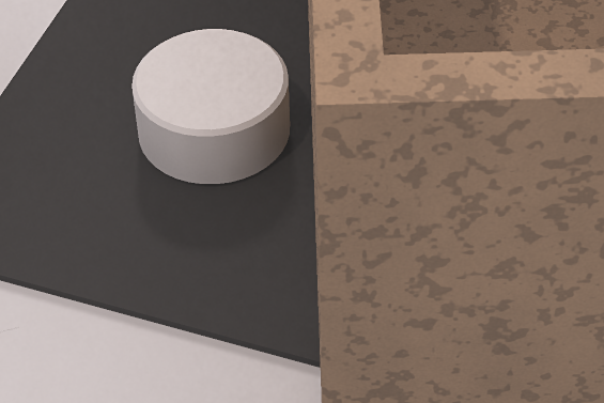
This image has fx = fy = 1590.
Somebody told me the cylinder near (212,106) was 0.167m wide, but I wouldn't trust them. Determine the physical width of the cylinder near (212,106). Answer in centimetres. 4.3 centimetres
